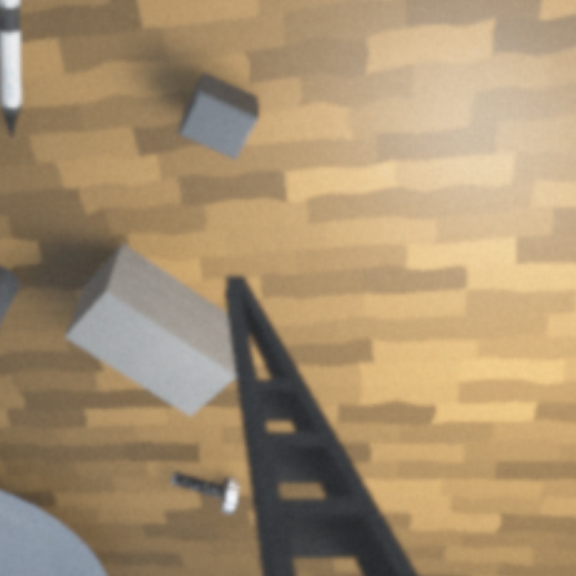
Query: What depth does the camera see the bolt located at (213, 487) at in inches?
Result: 19.9 inches.
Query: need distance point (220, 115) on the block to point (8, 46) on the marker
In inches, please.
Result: 4.7 inches.
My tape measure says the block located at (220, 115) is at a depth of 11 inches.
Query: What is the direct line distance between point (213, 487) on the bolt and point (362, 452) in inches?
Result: 4.1 inches.
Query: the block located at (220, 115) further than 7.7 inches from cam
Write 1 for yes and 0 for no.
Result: 1
